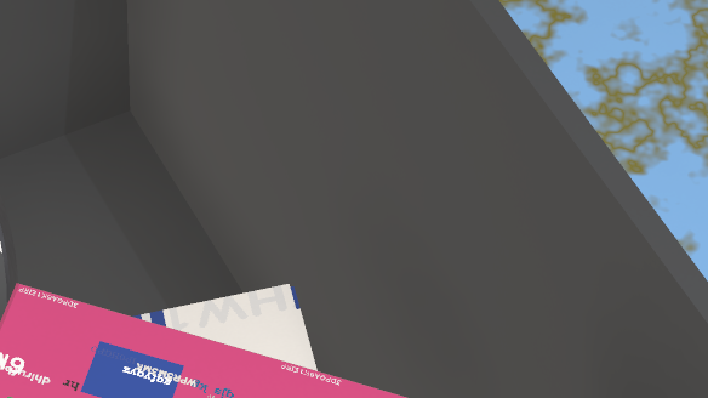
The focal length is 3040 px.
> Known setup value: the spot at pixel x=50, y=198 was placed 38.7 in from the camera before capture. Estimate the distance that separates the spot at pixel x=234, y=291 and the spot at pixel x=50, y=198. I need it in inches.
2.8 in
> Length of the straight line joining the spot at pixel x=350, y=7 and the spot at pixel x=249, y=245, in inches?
6.8 in
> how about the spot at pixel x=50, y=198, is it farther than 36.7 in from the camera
yes
